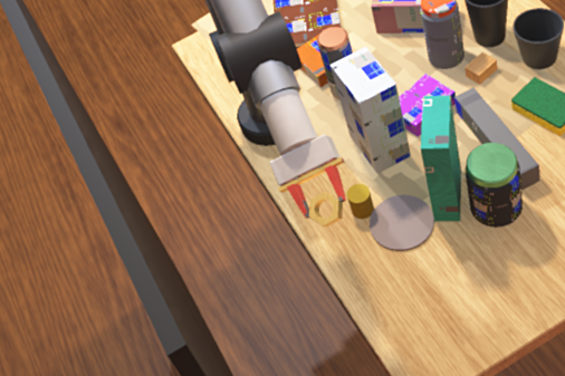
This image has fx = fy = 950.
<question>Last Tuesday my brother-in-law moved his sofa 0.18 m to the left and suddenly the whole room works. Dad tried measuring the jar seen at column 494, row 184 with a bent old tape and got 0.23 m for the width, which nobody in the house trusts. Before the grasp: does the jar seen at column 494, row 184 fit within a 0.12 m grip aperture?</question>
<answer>yes</answer>
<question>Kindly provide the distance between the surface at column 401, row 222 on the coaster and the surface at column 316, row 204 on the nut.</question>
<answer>The surface at column 401, row 222 on the coaster and the surface at column 316, row 204 on the nut are 0.26 m apart.</answer>
